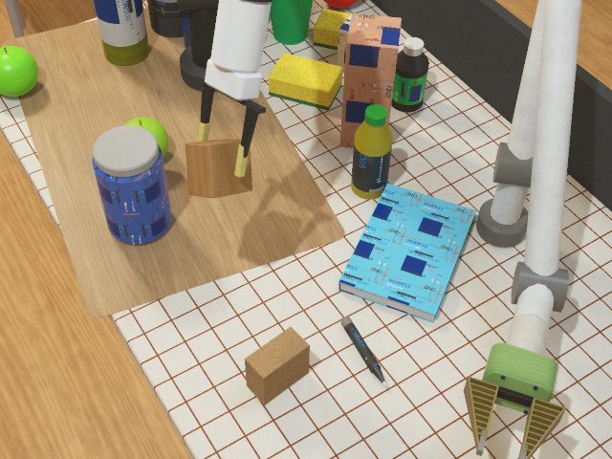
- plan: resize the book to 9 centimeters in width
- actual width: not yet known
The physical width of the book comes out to 13 centimeters.
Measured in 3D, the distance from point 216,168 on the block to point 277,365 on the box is 24 centimeters.
